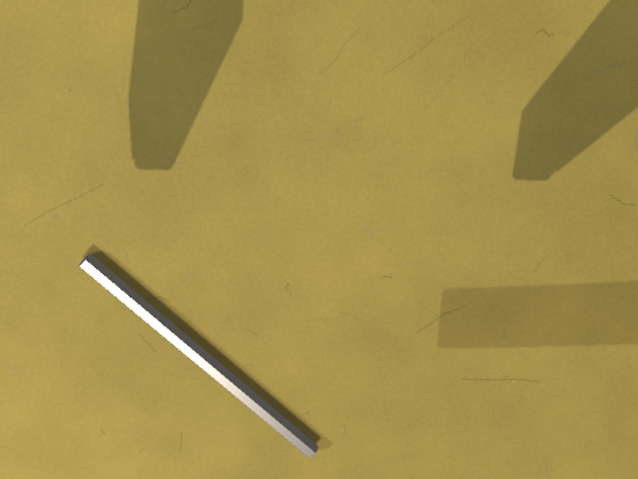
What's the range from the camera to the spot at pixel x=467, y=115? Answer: About 15.5 centimeters
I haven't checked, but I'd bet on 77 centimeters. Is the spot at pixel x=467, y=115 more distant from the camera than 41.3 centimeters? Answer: No
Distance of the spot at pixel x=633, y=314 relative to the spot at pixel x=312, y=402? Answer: About 8.7 centimeters
